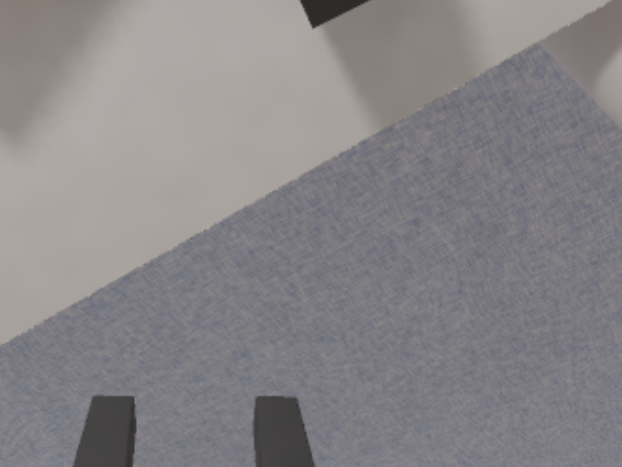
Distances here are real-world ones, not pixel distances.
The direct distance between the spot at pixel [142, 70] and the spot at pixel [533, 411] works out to 152.6 cm.
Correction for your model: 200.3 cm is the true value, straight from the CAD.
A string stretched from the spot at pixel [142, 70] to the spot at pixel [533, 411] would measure 200.3 cm.
